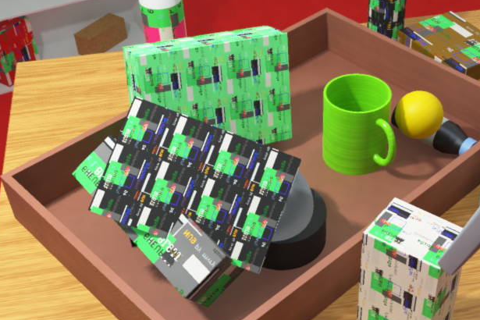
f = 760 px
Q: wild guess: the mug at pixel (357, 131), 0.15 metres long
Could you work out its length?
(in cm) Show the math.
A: Depth ≈ 106.7 cm
Endpoints: (359, 74), (359, 174)
Size in the image = 174 - 74 = 100 px
True size = depth * size in the image / focal length = 106.7 * 100 / 760 = 14.0 cm
